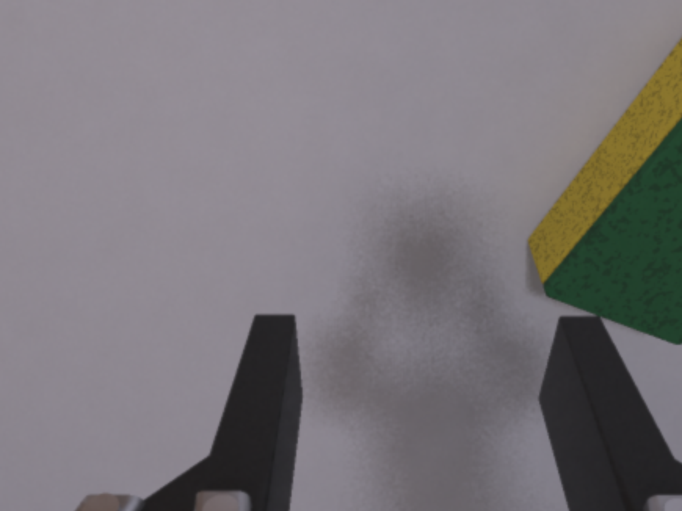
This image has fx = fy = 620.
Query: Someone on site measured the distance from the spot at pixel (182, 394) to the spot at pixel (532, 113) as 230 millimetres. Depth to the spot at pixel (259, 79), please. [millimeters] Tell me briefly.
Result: The depth is 232 millimetres.
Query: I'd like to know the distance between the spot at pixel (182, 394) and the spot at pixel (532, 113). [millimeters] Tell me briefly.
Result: 230 millimetres
